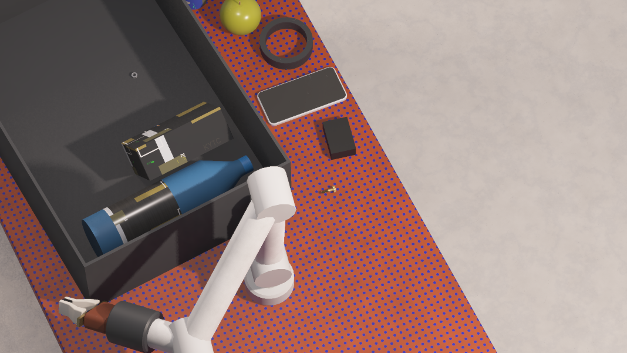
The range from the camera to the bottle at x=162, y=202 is 15.9 feet.
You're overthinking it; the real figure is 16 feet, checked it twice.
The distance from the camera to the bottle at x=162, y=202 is 16 feet.
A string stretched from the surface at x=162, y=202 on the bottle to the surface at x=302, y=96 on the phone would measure 1.2 feet.
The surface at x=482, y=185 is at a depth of 18.8 feet.
